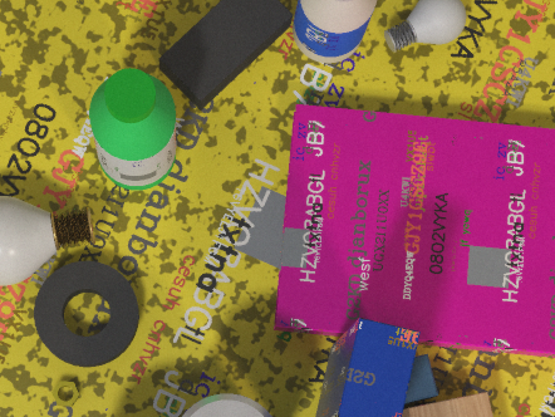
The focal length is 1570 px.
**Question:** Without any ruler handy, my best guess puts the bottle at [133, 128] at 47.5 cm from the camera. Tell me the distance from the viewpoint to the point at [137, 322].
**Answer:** Around 103 cm

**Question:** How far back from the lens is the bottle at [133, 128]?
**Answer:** Around 93.7 cm

